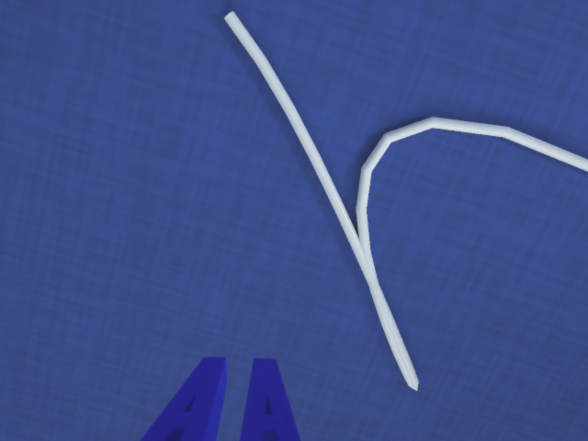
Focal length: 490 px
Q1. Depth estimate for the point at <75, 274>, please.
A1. approximately 23.5 cm

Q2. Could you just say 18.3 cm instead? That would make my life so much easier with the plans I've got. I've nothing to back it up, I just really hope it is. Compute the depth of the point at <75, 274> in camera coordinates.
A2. approximately 23.5 cm

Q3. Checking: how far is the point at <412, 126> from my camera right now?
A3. approximately 20.8 cm

